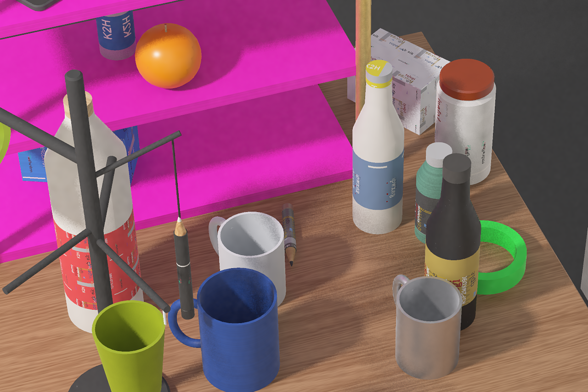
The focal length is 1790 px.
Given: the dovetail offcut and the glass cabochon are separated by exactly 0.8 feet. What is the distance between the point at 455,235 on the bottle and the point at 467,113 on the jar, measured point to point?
around 0.8 feet
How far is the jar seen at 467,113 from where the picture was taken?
around 7 feet
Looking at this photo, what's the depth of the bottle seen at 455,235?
around 6.3 feet
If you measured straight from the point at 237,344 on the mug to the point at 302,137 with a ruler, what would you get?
around 1.4 feet
